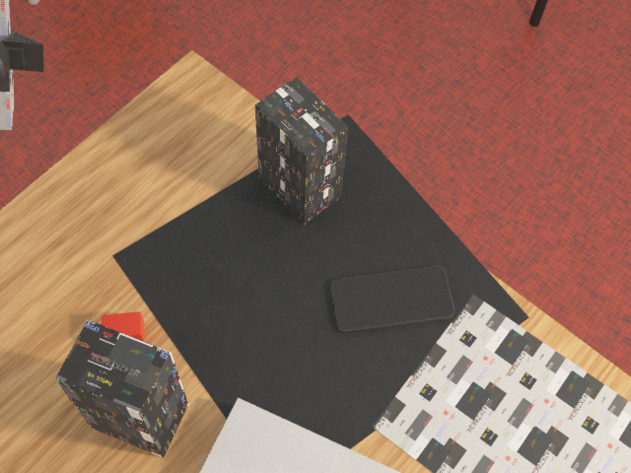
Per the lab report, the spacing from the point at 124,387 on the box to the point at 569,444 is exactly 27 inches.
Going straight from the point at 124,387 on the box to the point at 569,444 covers 27 inches.
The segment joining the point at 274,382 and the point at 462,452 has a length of 12 inches.
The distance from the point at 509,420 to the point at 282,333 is 15 inches.
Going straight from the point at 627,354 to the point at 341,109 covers 48 inches.
